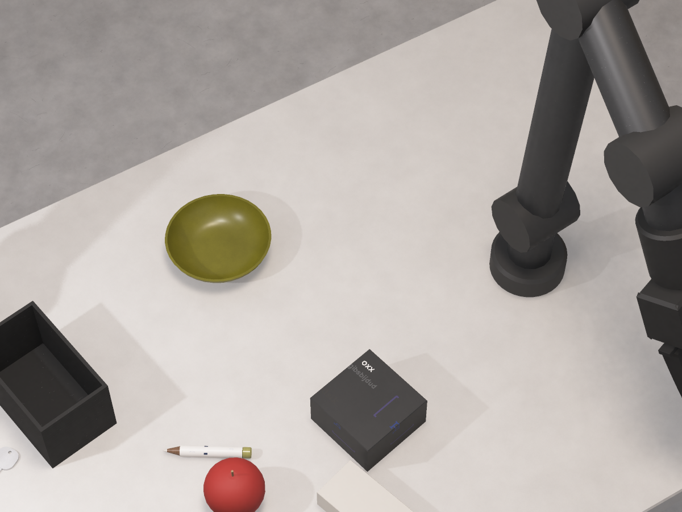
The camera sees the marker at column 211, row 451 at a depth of 1.8m.
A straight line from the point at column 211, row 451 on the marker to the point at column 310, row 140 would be 0.5m long.
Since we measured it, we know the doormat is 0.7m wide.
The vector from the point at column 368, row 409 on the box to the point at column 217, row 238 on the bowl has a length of 0.3m.
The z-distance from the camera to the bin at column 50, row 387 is 1.9m.
